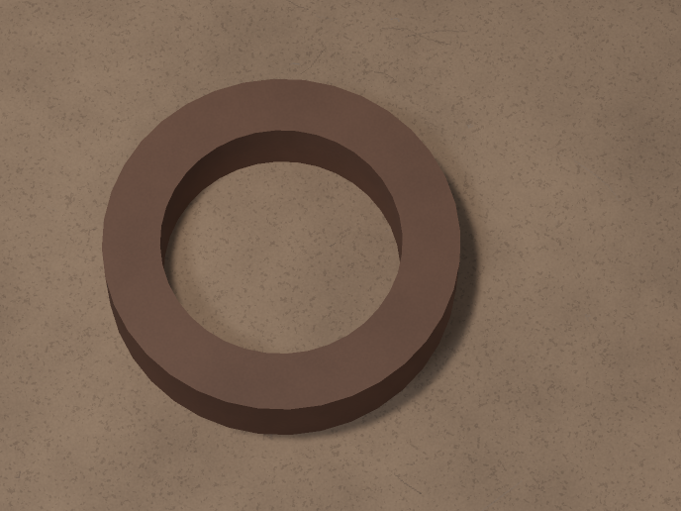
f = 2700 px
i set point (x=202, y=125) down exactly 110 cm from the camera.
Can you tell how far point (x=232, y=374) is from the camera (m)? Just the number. 1.059
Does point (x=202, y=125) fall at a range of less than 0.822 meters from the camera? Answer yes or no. No
